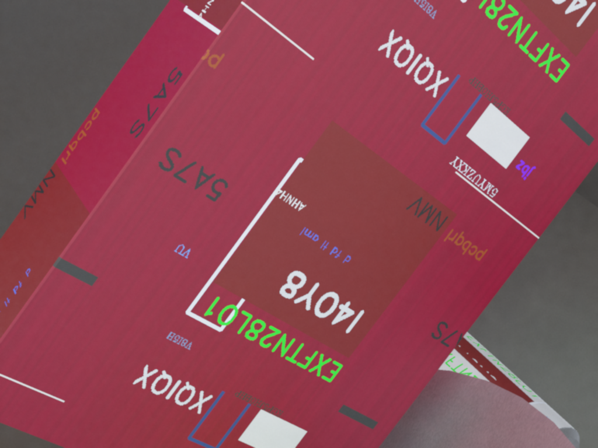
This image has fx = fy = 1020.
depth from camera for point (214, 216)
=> 40 centimetres
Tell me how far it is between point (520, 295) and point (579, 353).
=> 6 centimetres
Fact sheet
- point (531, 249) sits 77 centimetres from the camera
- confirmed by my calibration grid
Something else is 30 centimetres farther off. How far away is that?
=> 107 centimetres
